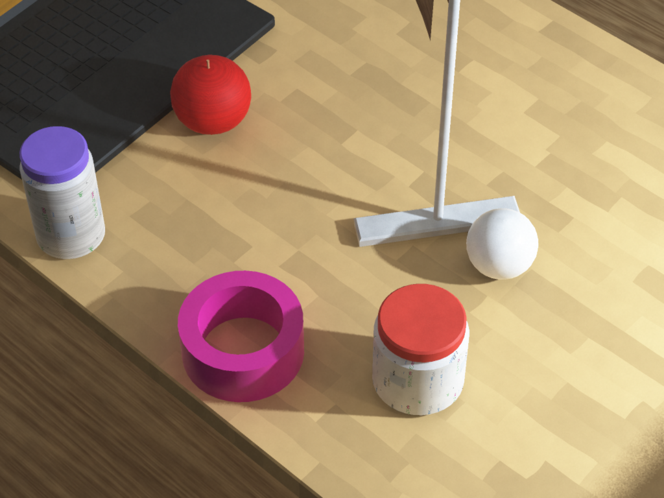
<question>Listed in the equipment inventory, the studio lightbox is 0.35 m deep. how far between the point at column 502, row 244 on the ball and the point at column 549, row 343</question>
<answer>~0.1 m</answer>
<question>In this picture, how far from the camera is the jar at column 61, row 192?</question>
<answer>~1.41 m</answer>
